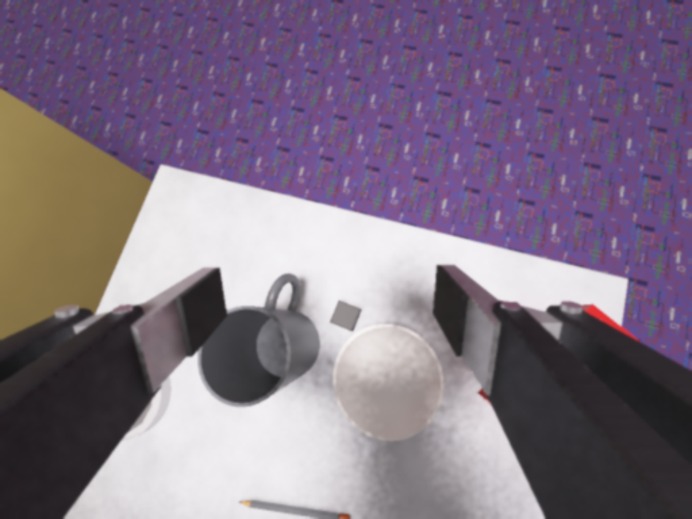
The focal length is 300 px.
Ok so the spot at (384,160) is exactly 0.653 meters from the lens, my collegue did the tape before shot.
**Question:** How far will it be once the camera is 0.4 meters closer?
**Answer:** 0.253 meters.

